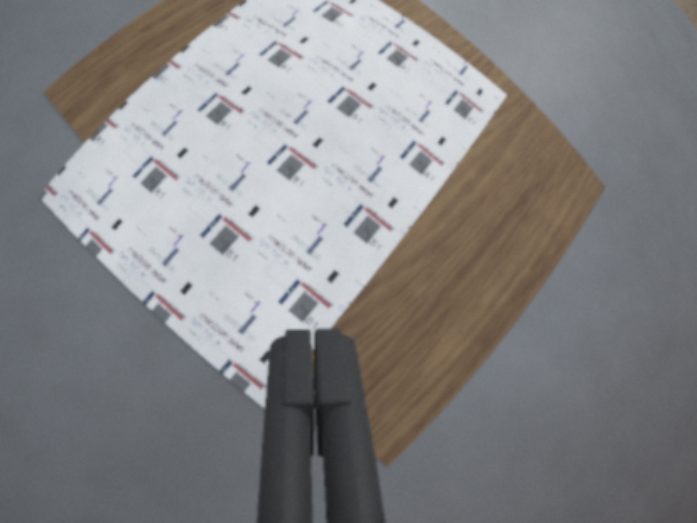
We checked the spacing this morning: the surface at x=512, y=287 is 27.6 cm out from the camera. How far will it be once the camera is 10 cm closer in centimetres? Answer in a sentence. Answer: That comes to 17.6 cm.
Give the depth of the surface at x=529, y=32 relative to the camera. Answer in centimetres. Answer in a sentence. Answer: In camera coordinates, the surface at x=529, y=32 has a depth of 33.1 cm.
